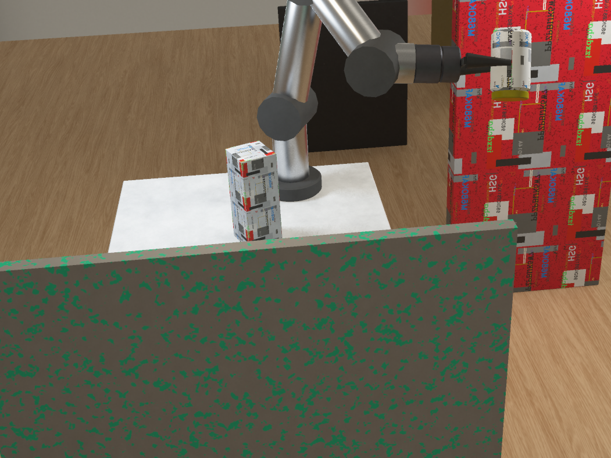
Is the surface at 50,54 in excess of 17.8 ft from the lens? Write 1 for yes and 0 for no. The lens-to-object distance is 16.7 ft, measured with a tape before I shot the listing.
0
